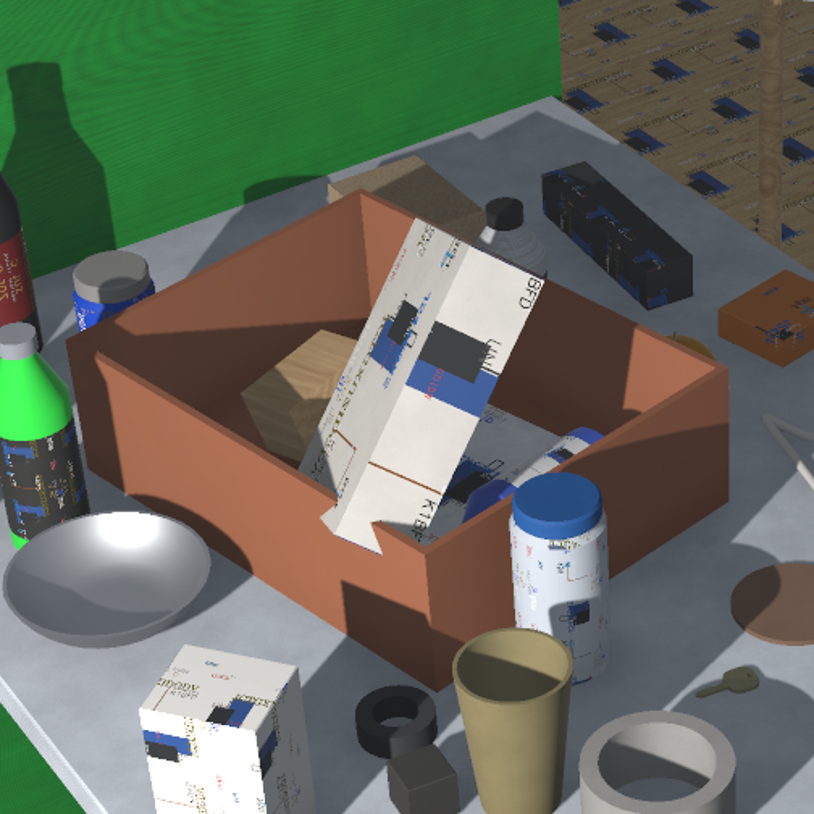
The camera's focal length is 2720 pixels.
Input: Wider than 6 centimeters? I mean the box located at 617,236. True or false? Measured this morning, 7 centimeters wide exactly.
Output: True
